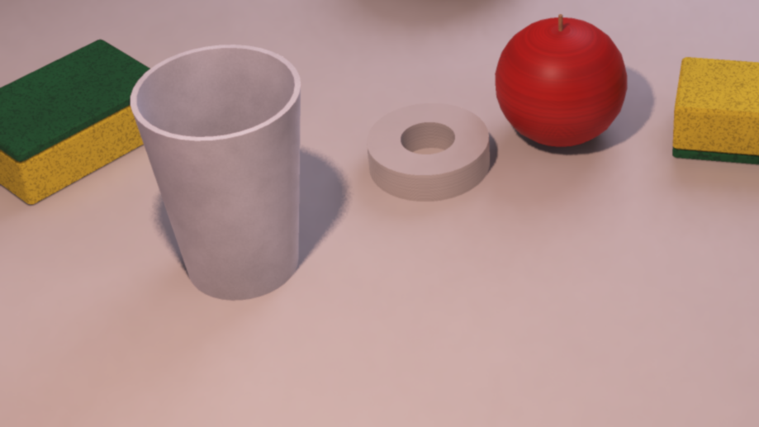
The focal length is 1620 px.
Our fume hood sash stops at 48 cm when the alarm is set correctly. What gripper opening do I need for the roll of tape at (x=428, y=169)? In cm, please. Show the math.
Depth ~ 93.6 cm
Opposite edges: (367, 152), (489, 152)
Span in pixels = 489 - 367 = 122 px
True span = depth * span in pixels / focal length = 93.6 * 122 / 1620 = 7.0 cm
